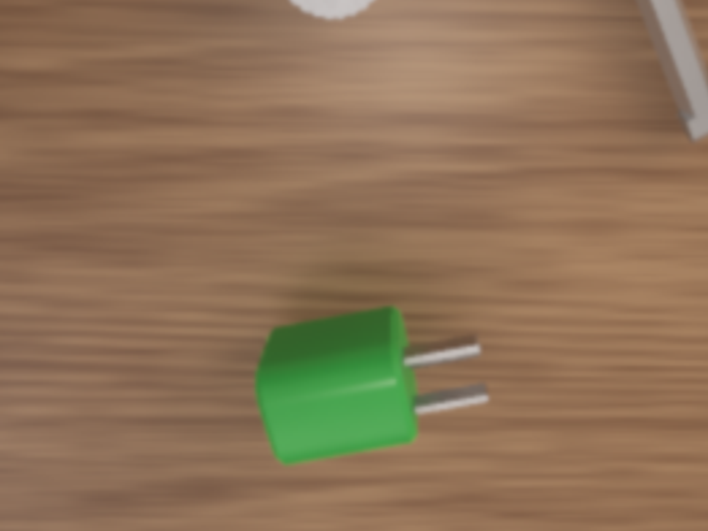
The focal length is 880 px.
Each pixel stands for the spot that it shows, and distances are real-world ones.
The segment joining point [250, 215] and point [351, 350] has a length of 1.7 in.
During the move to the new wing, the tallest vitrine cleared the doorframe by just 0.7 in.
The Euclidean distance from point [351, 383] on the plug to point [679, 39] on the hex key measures 3.9 in.
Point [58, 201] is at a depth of 8.4 in.
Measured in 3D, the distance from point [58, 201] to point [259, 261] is 1.9 in.
